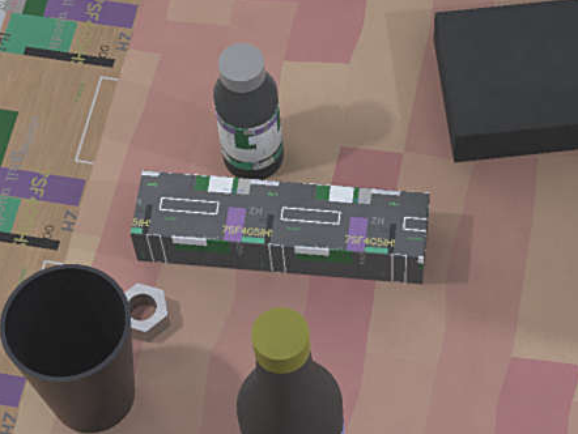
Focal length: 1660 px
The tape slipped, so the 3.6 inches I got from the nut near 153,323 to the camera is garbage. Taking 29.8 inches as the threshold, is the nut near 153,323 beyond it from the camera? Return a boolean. True
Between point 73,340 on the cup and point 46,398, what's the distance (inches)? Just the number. 2.6
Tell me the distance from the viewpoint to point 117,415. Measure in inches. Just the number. 42.1
